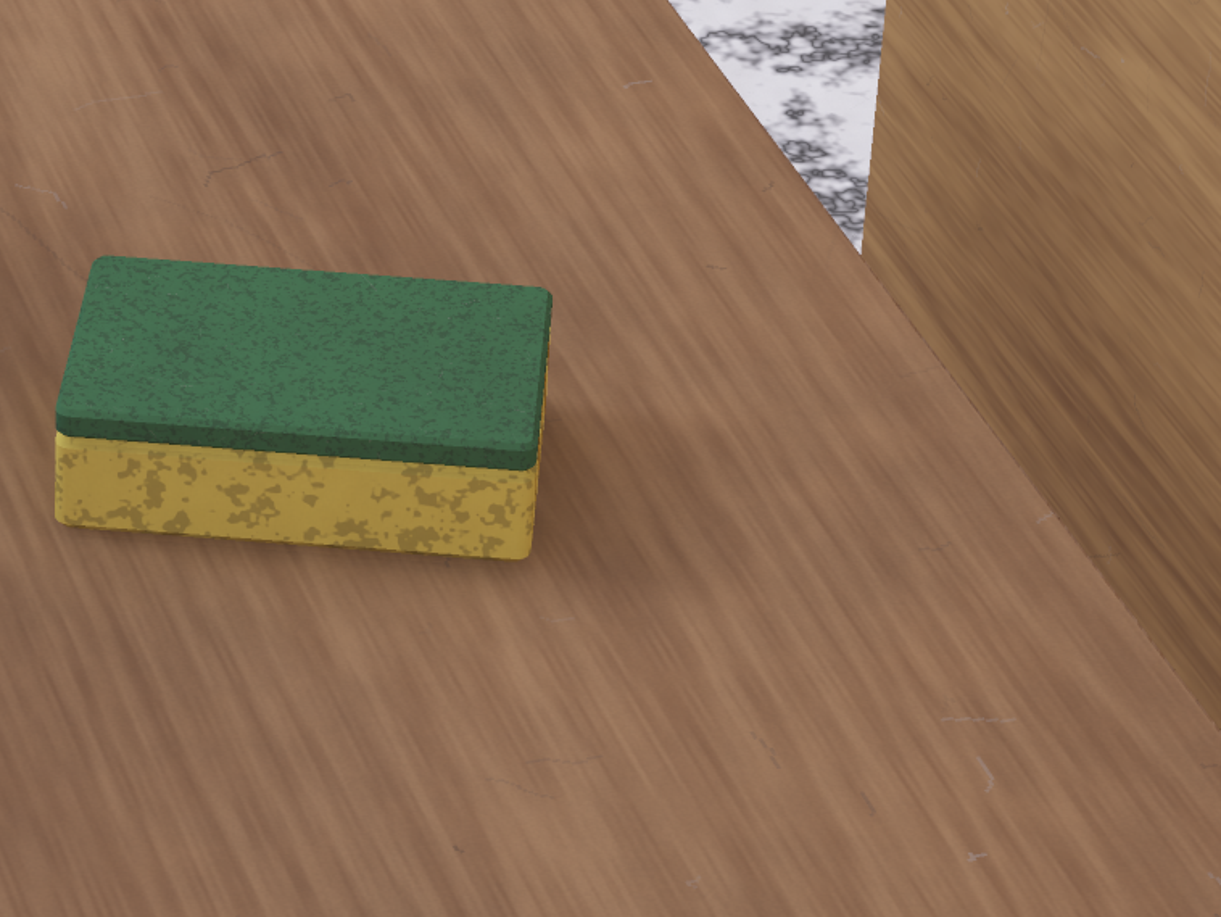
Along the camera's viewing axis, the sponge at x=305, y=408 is 938 mm out.
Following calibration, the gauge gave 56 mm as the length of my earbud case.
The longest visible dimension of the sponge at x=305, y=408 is 89 mm.
